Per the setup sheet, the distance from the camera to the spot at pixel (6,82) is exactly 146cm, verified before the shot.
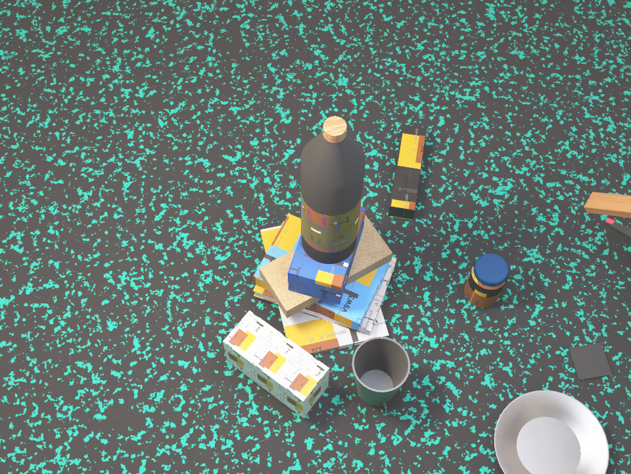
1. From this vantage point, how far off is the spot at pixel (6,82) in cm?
Depth: 146cm.
